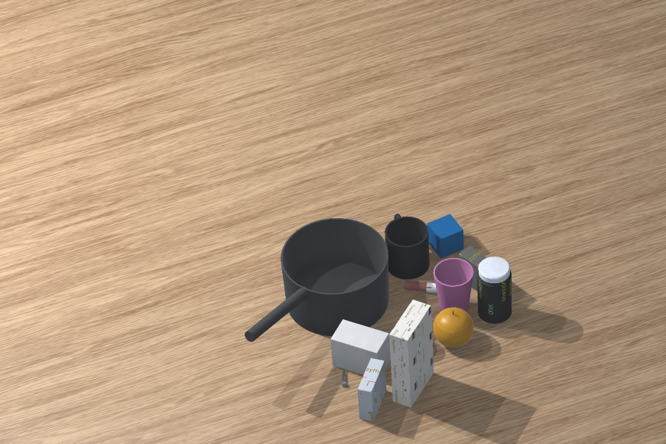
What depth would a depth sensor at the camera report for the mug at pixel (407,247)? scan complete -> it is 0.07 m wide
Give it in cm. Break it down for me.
Actual size = 7.0 cm, as given
Edge pixels: (387, 247), (428, 245)
Size in the image = sqrt((428 - 387)**2 + (247 - 245)**2) = 41 px
Focal length ~ 2660 px
Distance = focal length * actual size / size in the image = 2660 * 7.0 / 41 = 454.1 cm
